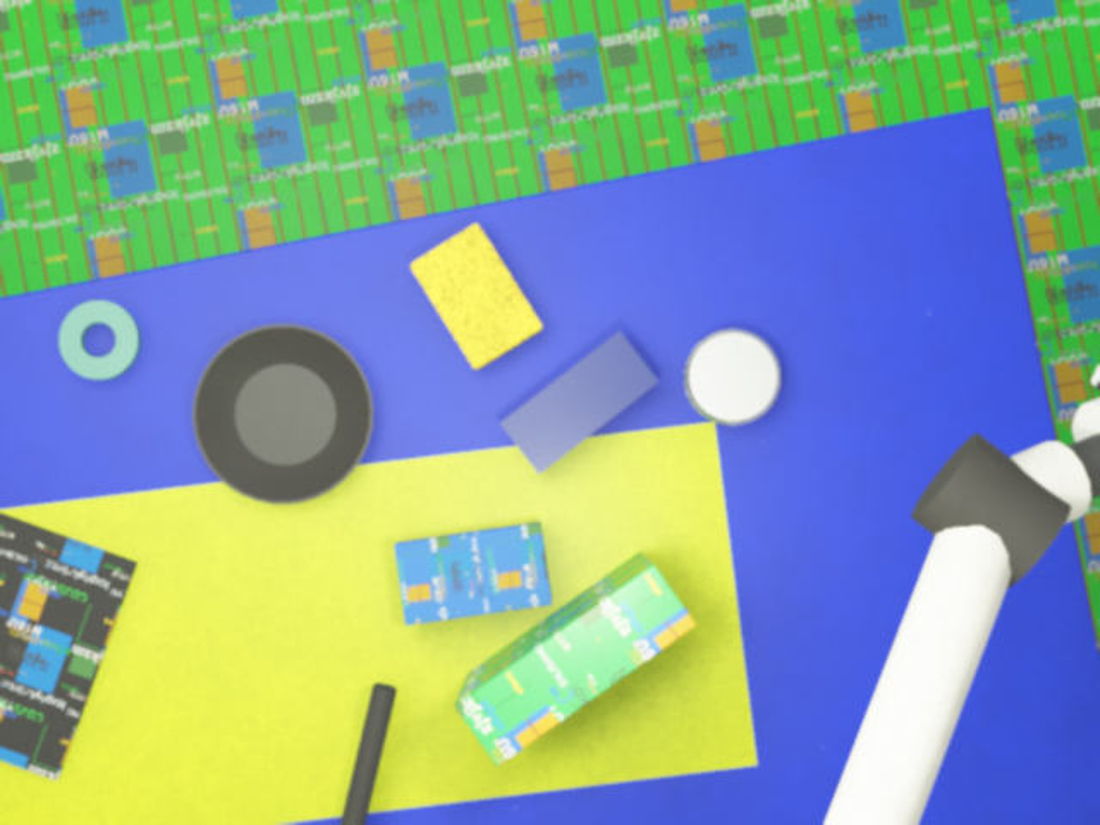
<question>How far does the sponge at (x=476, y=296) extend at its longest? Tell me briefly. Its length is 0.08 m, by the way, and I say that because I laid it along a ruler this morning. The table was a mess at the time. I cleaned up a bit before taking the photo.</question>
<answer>Based on your figure, 0.08 m.</answer>
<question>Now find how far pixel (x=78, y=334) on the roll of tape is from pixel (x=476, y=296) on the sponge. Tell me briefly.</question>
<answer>0.26 m</answer>
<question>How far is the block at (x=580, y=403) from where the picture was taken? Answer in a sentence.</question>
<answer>That's 1.5 m.</answer>
